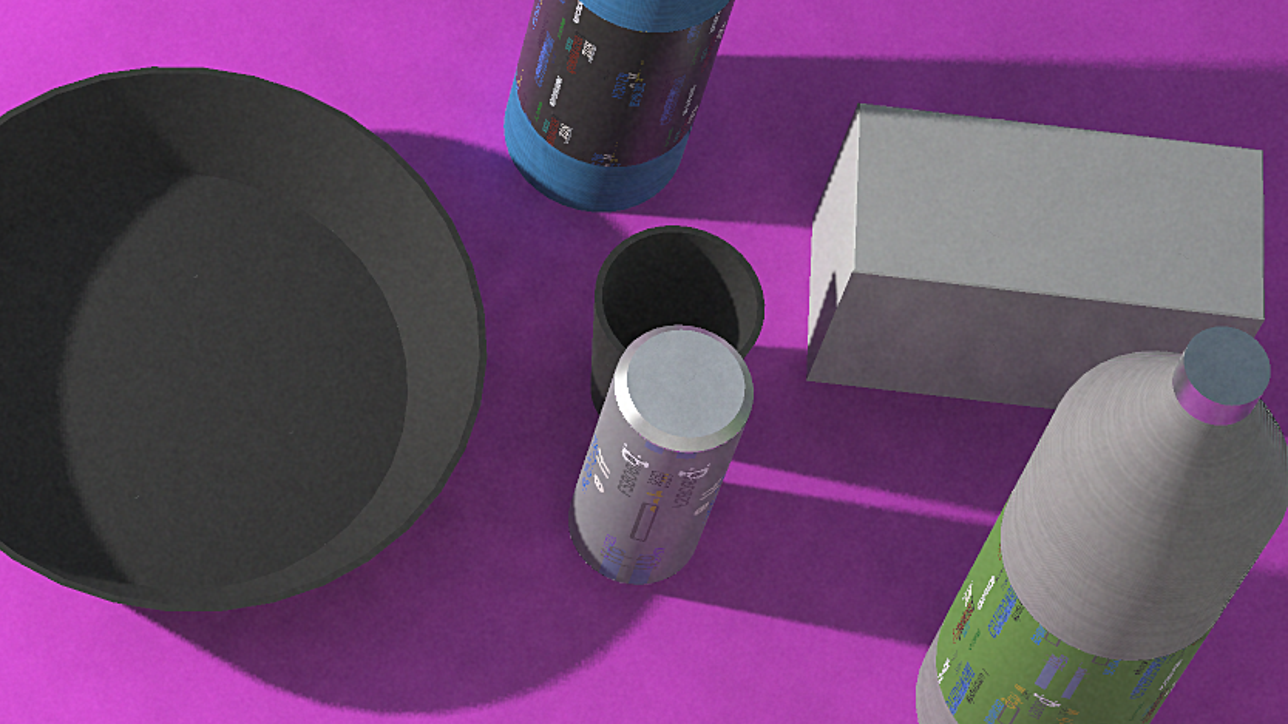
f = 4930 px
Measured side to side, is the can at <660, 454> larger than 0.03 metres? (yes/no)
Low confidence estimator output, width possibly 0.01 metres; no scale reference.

Yes.

